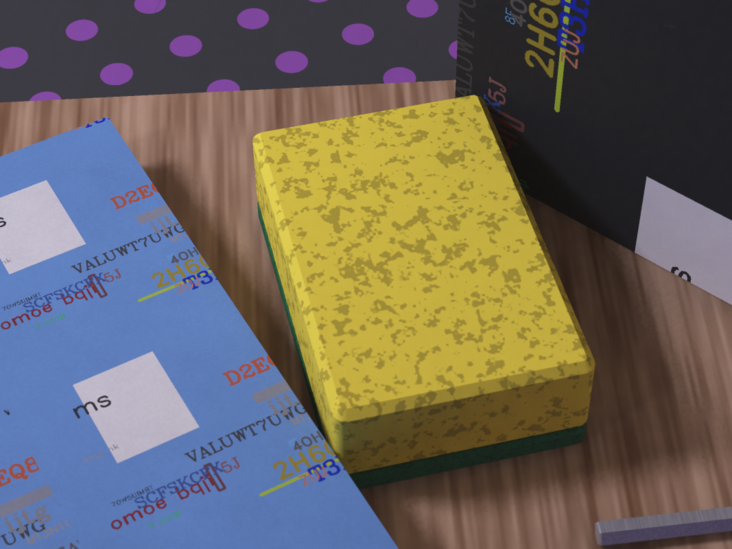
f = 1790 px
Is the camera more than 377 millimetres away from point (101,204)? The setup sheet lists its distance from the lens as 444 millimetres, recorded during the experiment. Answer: Yes
